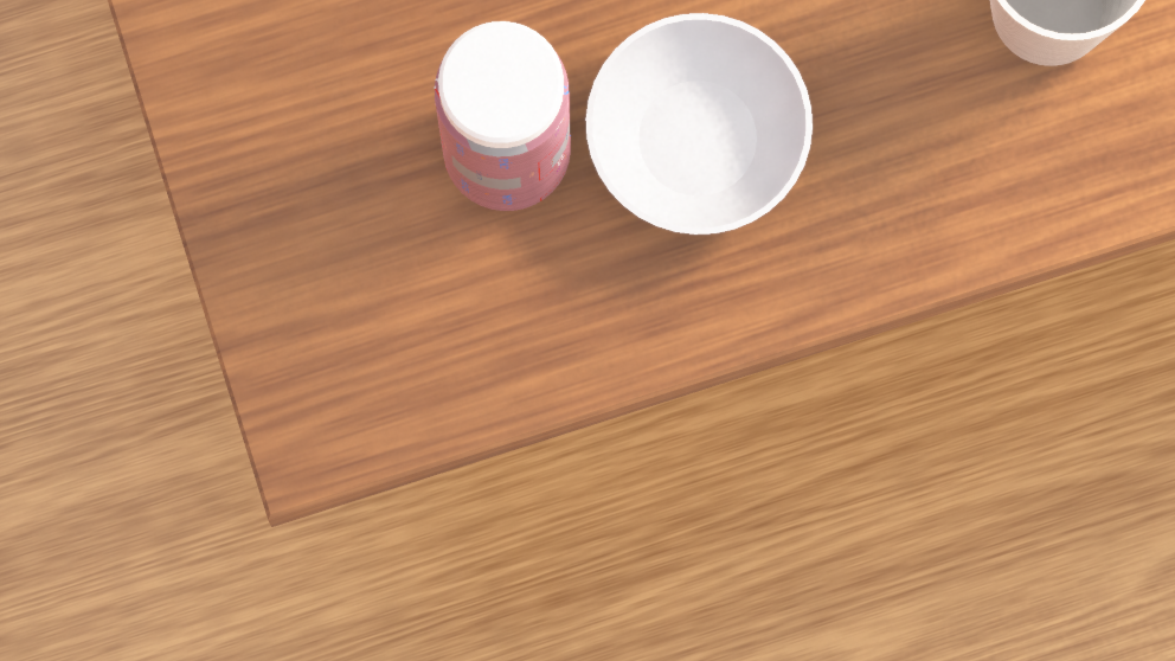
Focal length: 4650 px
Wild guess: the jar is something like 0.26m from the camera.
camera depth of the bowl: 2.26m.
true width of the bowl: 0.11m.
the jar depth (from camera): 2.11m.
